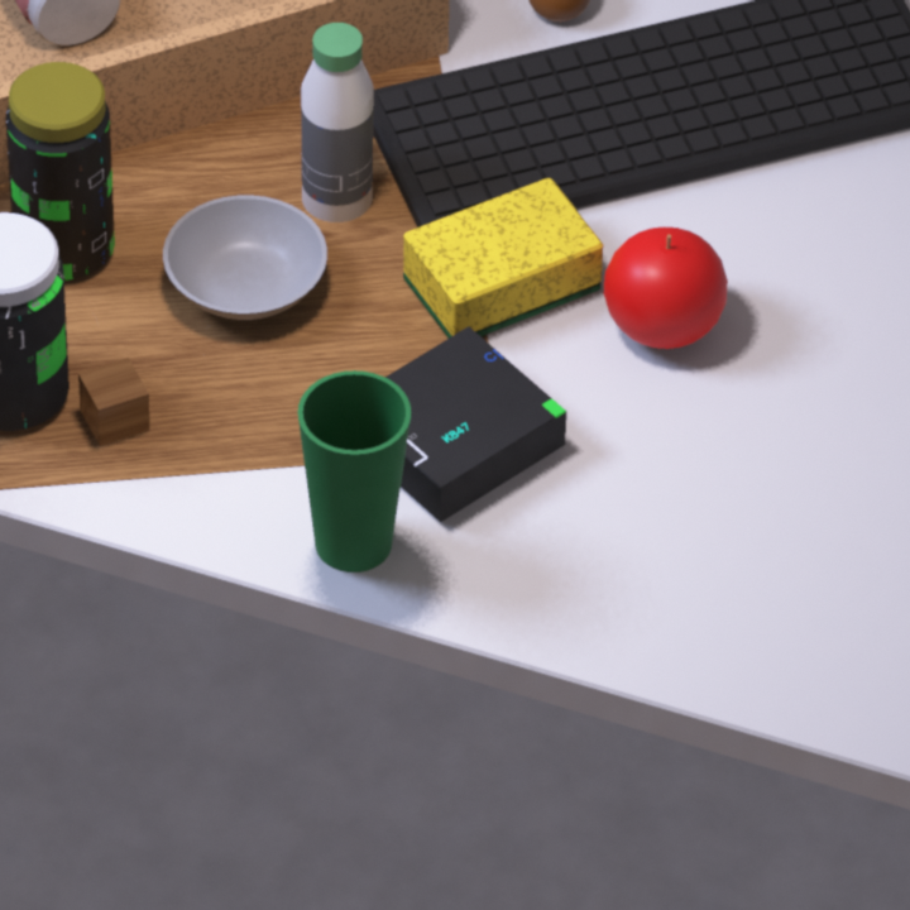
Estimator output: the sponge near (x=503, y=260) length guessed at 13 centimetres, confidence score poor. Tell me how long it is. About 11 centimetres.
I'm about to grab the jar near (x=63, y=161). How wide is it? About 6 centimetres.
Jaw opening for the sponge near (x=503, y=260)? About 8 centimetres.
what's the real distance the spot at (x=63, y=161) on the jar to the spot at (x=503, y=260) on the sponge About 27 centimetres.
